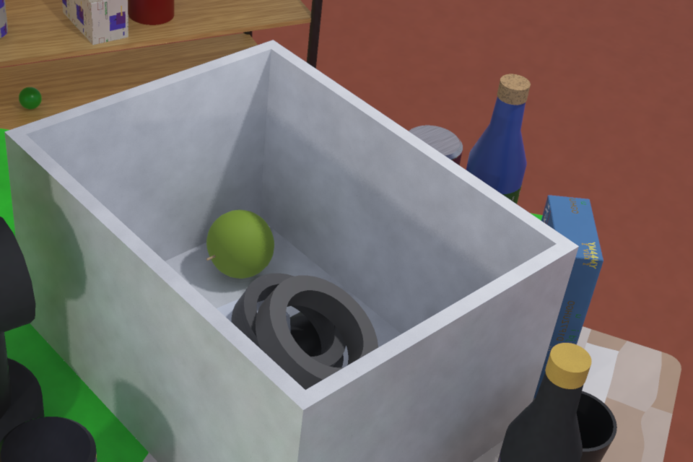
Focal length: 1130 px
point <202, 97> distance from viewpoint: 1105 millimeters
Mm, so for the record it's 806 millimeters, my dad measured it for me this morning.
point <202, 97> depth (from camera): 806 millimeters
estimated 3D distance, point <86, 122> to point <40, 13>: 712 millimeters
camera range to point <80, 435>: 633 millimeters
